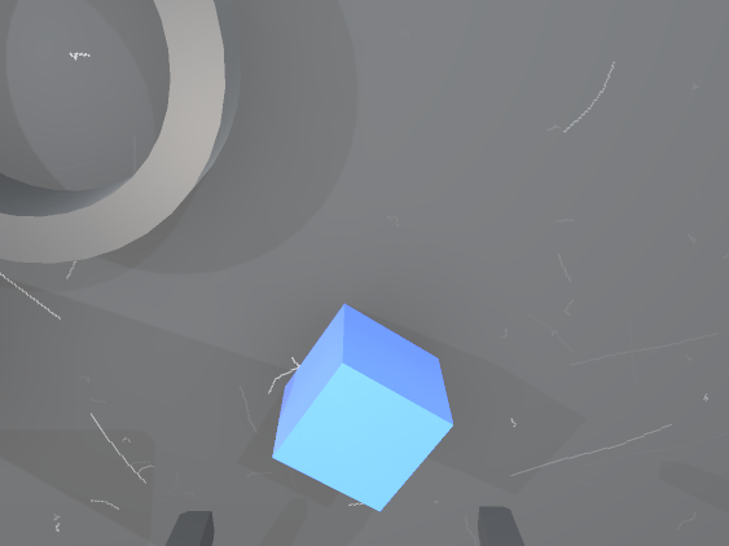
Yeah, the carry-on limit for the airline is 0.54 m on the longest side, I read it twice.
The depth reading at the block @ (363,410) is 0.174 m.
